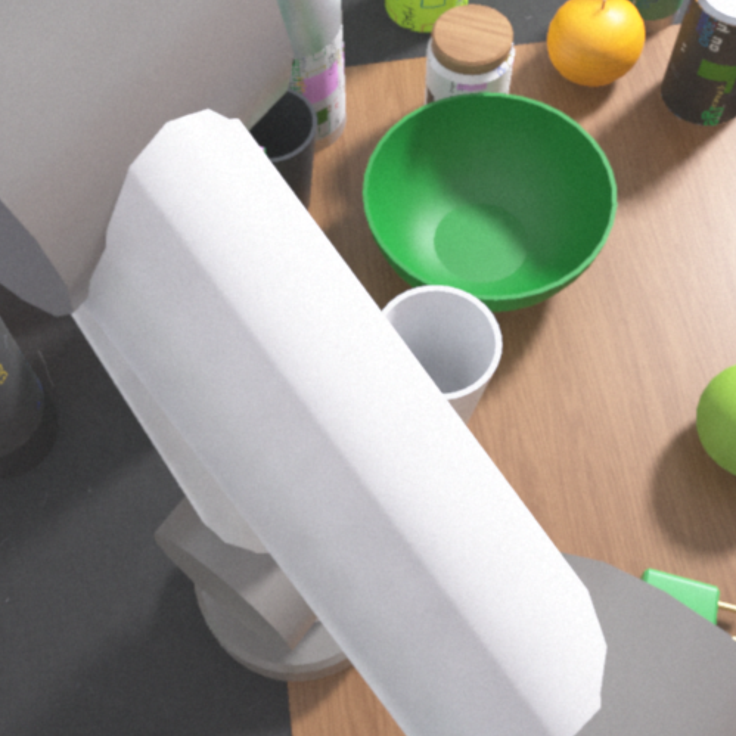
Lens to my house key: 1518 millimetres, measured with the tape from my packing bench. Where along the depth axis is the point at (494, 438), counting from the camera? 801 millimetres
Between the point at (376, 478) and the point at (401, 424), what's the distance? 18 millimetres
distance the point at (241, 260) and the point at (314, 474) 66 millimetres
